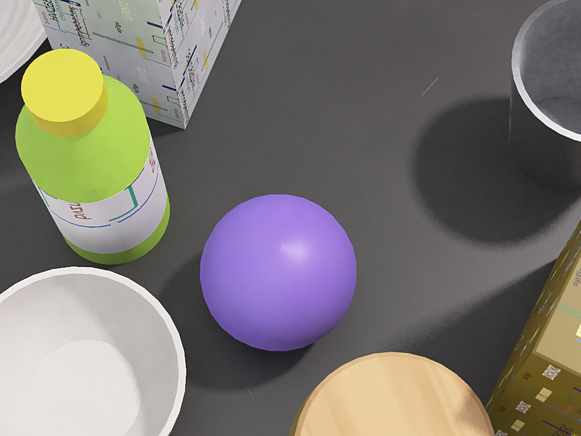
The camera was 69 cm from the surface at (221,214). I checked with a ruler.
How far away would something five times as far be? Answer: Going by the figure you gave, it's 345 cm.
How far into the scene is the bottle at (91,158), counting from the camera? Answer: The camera is 56.5 cm from the bottle at (91,158).
